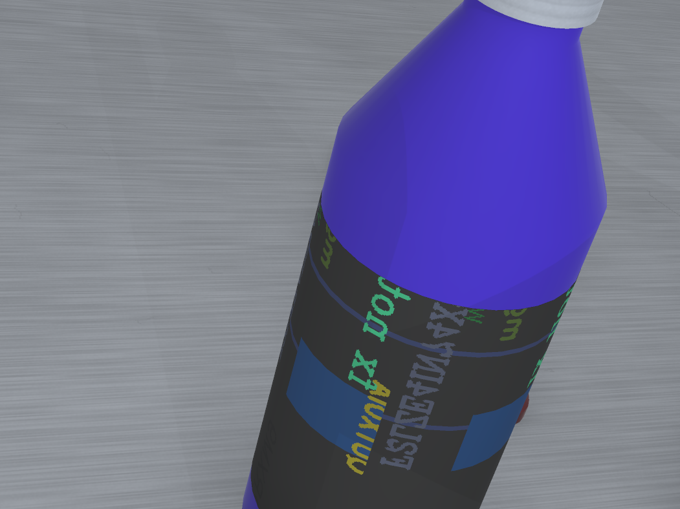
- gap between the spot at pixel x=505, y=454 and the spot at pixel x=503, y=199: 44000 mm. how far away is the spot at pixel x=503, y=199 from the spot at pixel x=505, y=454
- About 158 mm, going by the photo. Is 44000 mm a typo?
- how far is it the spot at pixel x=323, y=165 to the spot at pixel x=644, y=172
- approx. 162 mm
